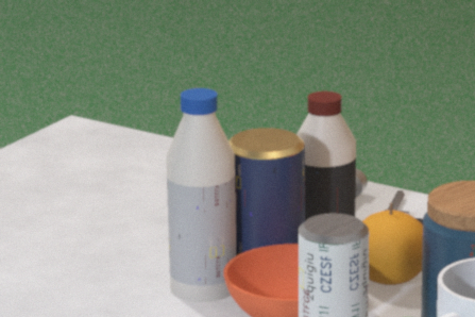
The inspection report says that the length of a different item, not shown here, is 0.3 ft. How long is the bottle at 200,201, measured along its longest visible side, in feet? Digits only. 0.6
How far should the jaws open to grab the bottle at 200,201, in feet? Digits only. 0.2
